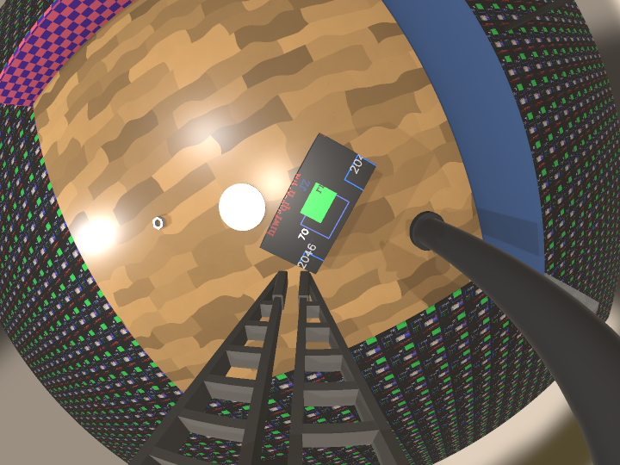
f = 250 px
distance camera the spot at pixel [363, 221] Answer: 0.532 meters.
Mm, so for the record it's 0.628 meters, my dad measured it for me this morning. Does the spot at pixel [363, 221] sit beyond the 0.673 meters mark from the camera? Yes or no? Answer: No.
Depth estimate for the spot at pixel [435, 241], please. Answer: 0.526 meters.
